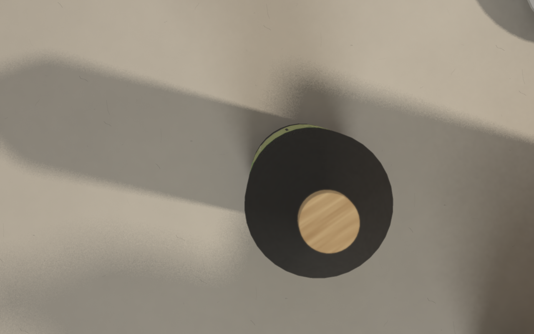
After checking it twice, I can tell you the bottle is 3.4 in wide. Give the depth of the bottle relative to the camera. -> 15.8 in.
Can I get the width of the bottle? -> The answer is 3.4 in.
